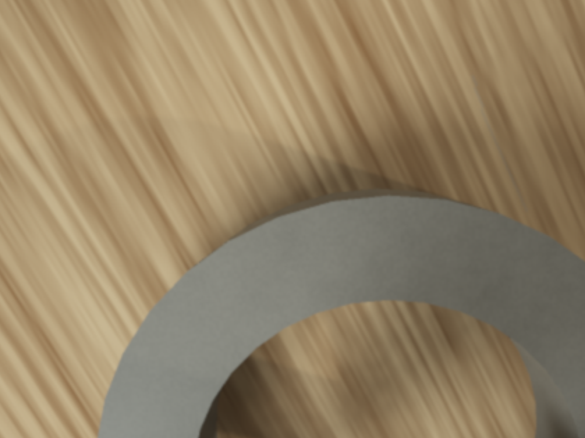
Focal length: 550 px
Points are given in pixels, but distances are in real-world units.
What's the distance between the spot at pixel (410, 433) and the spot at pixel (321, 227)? 6.1 centimetres
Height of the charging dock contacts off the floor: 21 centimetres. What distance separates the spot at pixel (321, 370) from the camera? 12.4 centimetres
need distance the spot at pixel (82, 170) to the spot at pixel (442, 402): 9.7 centimetres
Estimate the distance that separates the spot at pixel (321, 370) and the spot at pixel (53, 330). 6.2 centimetres
